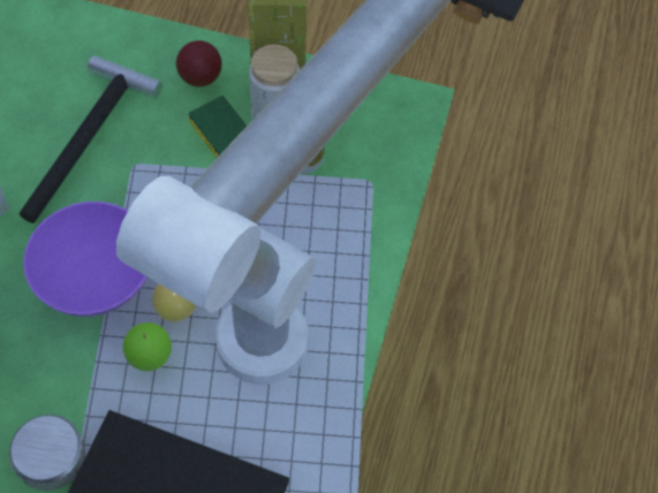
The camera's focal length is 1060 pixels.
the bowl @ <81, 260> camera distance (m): 1.39
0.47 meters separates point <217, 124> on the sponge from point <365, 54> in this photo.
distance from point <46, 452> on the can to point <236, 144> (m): 0.49
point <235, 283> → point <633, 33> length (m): 2.07
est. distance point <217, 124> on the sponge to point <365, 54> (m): 0.47
